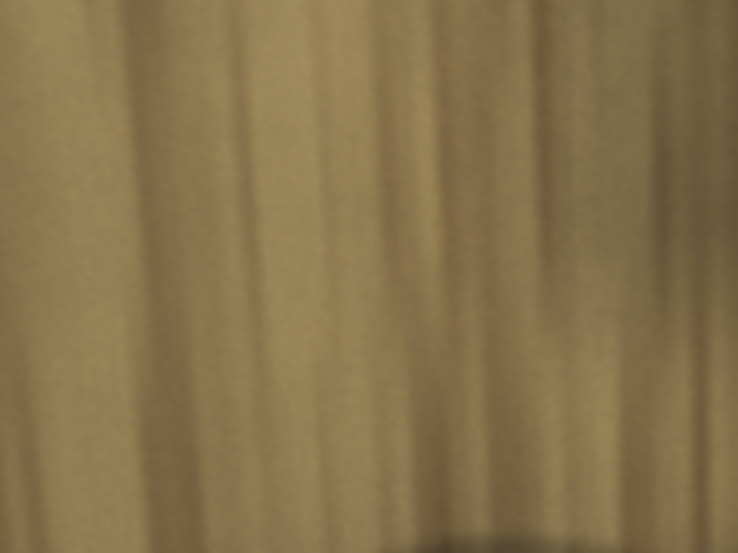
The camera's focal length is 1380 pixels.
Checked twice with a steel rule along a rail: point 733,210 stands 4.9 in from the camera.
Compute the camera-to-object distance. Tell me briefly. Relative to the camera, point 733,210 sits at a depth of 4.9 in.
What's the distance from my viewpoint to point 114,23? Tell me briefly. Seen from the camera, point 114,23 lies at a depth of 4.8 in.
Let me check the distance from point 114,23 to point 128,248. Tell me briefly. The segment joining point 114,23 and point 128,248 has a length of 0.8 in.
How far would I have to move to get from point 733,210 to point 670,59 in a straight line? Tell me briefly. The distance from point 733,210 to point 670,59 is 0.6 in.
